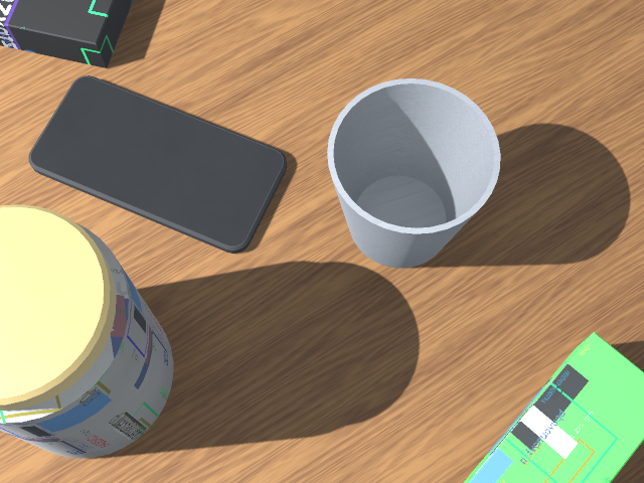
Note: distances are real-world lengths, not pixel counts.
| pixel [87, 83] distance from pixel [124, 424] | 22 centimetres |
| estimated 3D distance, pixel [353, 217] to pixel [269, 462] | 14 centimetres |
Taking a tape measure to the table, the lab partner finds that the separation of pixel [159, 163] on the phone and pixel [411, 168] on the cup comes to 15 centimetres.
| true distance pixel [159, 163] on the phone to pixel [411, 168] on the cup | 15 centimetres |
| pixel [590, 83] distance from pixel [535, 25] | 5 centimetres |
